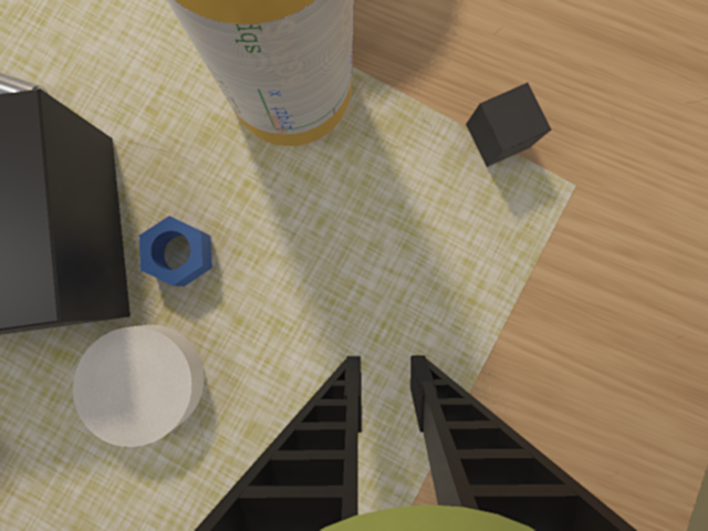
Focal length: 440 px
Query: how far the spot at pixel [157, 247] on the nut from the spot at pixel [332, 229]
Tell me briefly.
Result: 0.076 m or so.
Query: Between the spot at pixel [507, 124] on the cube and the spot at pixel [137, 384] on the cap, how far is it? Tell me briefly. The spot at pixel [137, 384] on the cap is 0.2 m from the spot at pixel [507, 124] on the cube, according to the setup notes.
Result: 0.2 m
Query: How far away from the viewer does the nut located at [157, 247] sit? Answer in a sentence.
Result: The depth is 0.207 m.
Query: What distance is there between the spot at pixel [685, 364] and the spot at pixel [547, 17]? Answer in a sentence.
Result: I get 0.187 m.
